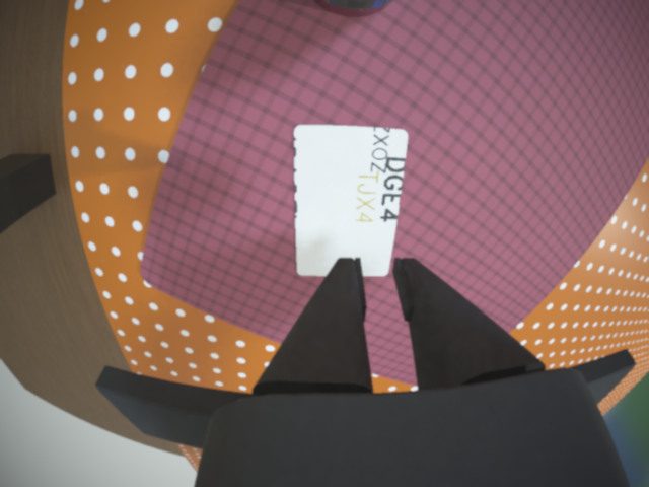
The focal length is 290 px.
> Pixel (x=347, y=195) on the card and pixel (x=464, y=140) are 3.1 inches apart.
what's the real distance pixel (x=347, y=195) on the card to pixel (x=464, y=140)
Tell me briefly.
I'll go with the given 3.1 inches.
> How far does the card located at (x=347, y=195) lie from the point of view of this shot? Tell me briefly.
Depth: 6.7 inches.
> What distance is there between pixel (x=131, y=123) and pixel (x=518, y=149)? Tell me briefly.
Straight line: 9.7 inches.
